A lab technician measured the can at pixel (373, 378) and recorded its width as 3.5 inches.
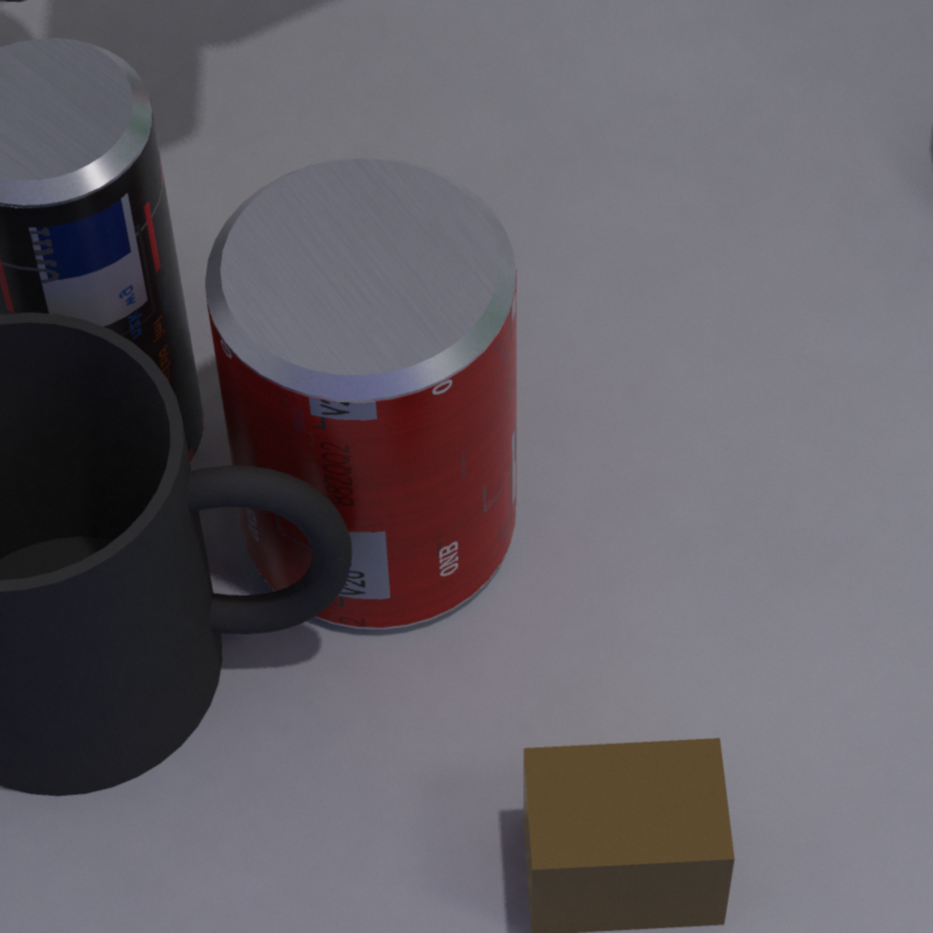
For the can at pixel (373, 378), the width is 3.5 inches.
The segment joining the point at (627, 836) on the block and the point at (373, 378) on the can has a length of 6 inches.
